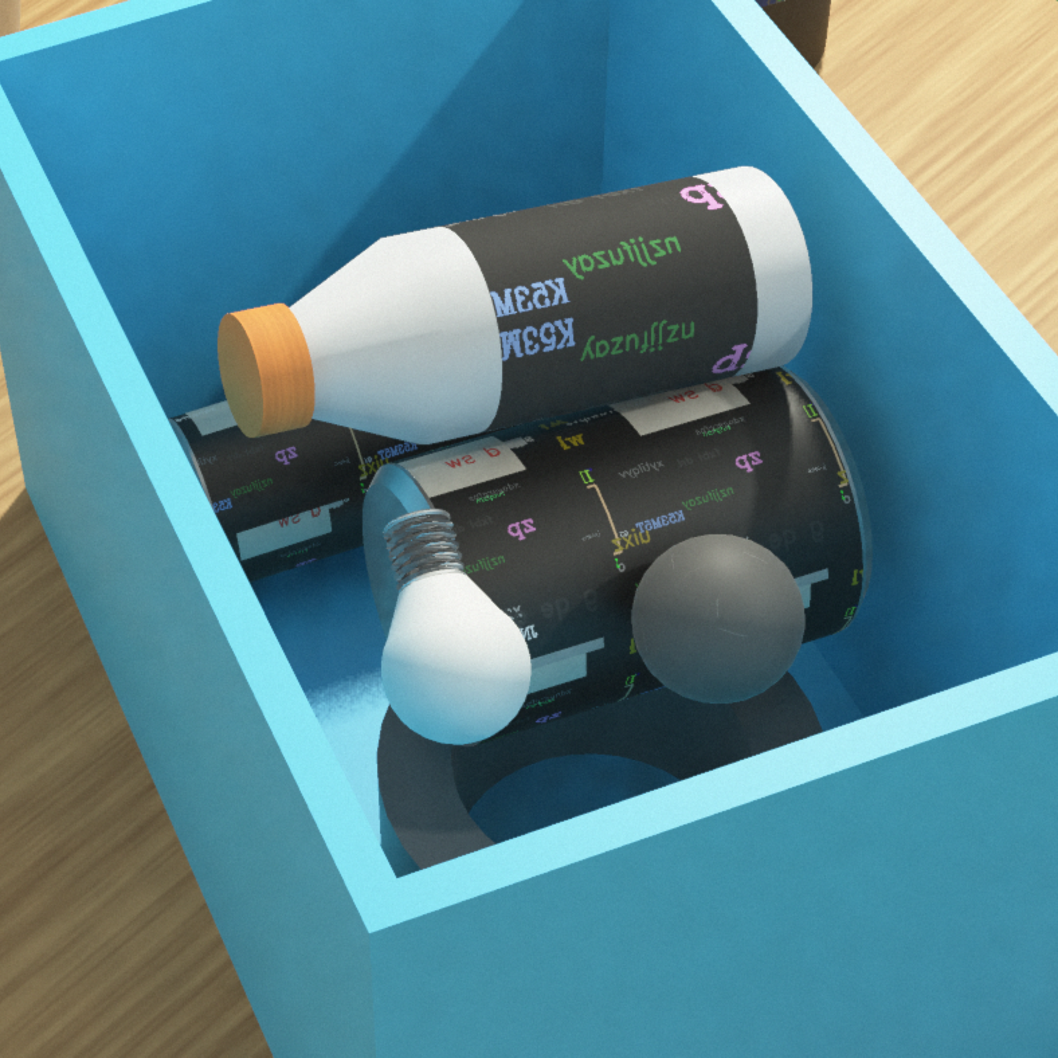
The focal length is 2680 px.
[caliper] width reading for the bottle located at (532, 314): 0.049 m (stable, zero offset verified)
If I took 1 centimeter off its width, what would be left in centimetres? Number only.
3.9

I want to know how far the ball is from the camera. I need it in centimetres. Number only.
60.8

